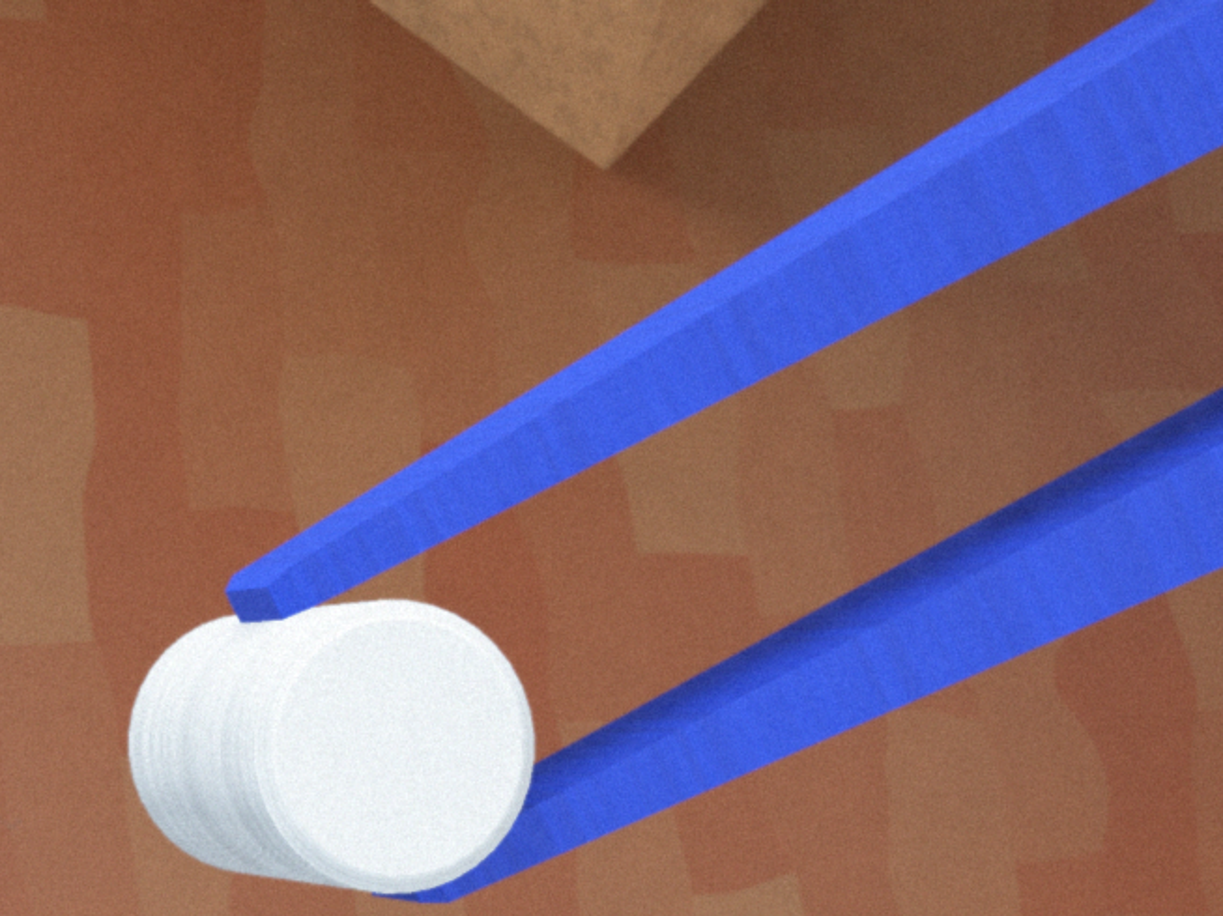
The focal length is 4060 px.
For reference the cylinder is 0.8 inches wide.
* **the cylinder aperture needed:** 0.8 inches.
